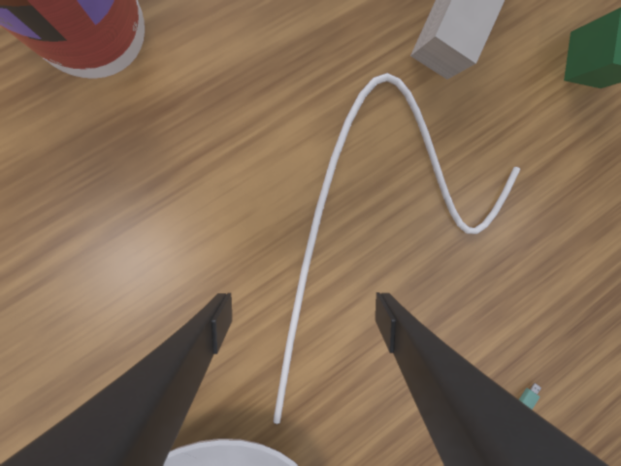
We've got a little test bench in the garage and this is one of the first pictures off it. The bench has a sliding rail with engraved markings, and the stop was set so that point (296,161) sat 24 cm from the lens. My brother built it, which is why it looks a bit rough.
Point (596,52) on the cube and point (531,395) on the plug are 27 cm apart.
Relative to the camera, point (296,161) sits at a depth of 24 cm.
